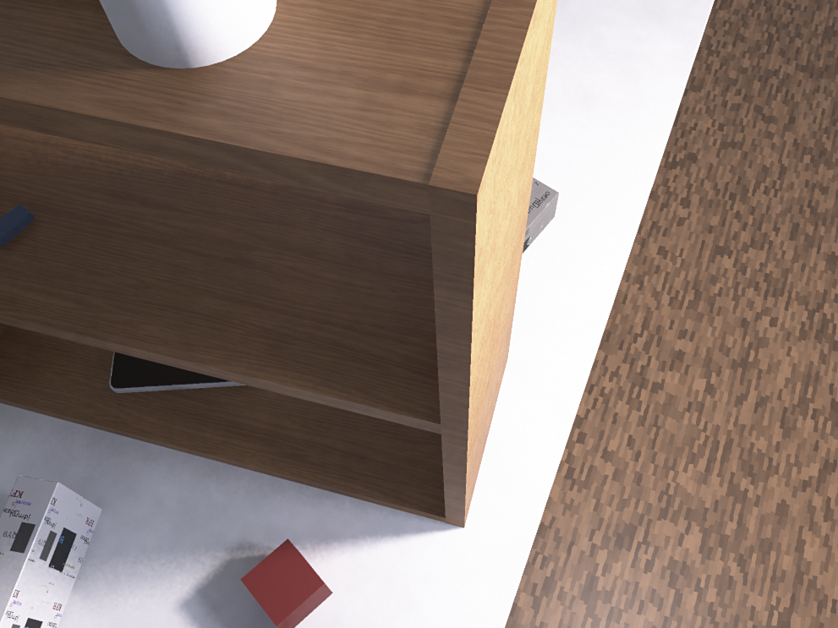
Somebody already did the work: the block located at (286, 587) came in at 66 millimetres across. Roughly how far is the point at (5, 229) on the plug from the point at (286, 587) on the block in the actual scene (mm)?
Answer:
Around 461 millimetres
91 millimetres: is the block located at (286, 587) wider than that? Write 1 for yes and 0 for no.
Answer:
0
